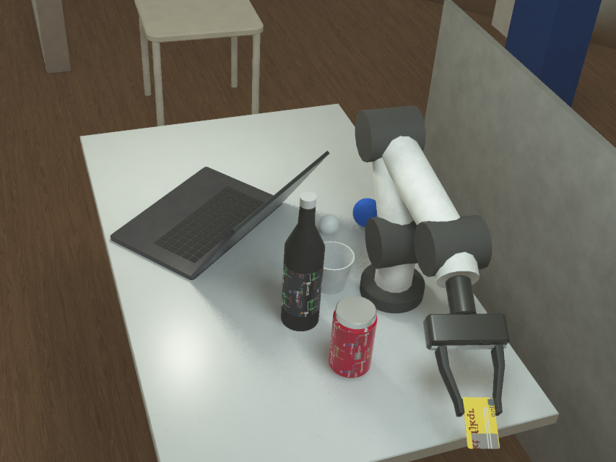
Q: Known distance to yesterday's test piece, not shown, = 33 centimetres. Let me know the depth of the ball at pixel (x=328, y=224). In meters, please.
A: 1.87 m
